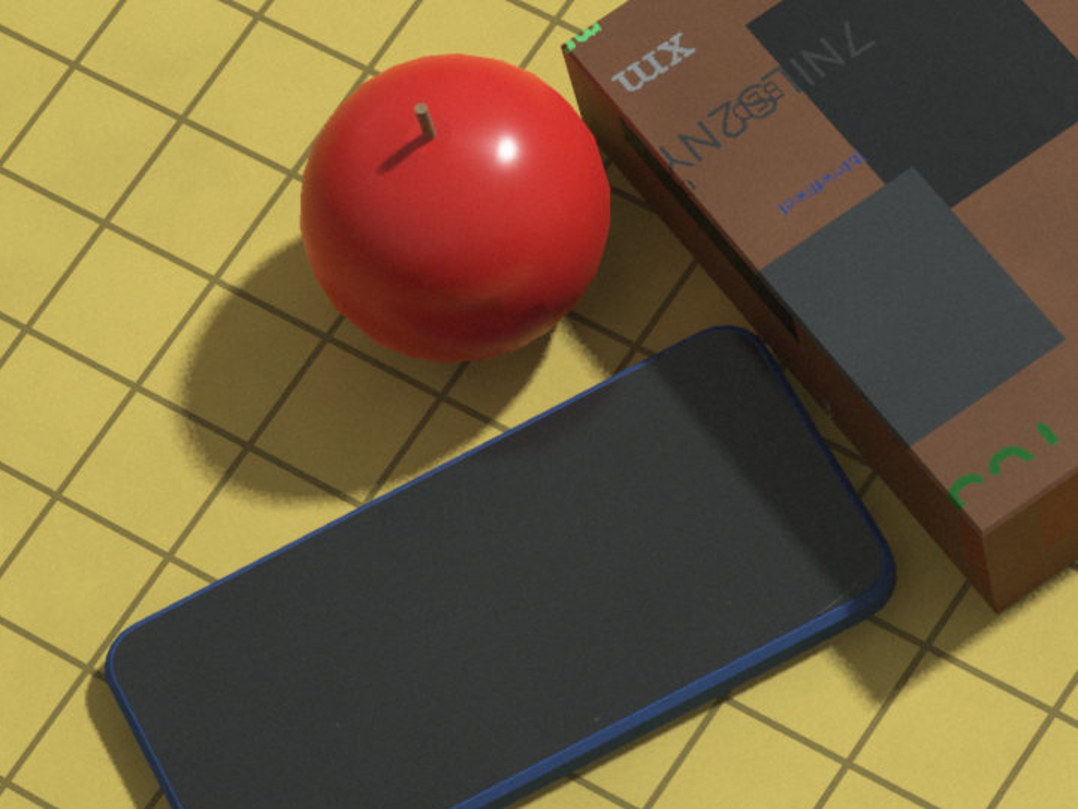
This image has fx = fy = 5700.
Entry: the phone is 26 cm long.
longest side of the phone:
26 cm
